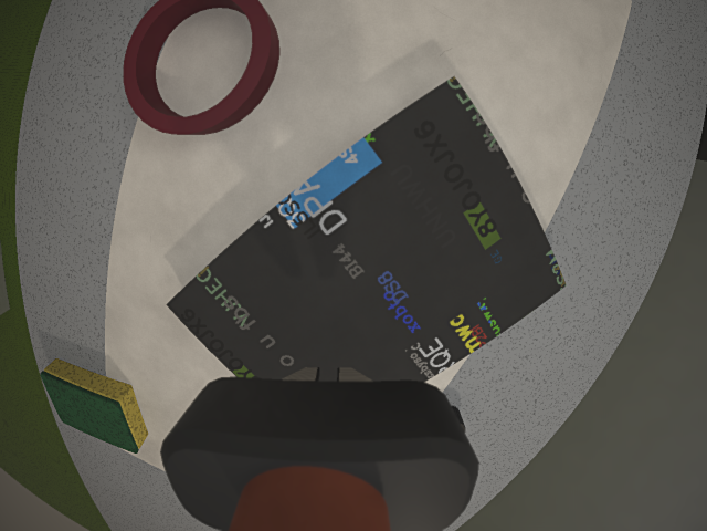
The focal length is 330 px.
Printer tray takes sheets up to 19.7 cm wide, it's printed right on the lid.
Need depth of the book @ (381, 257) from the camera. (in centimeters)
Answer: 18.5 cm
